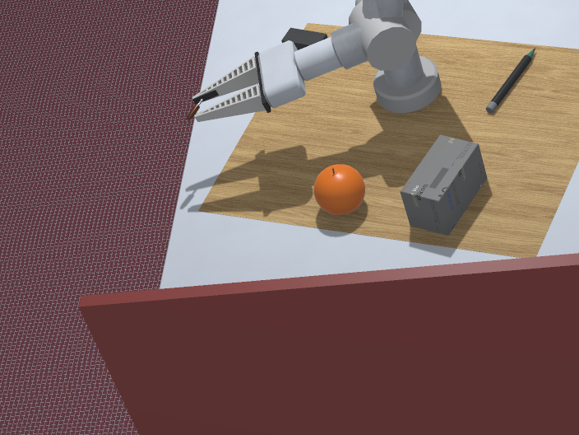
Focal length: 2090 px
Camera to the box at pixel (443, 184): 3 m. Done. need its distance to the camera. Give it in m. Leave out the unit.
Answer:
3
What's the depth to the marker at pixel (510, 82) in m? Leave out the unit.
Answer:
3.2
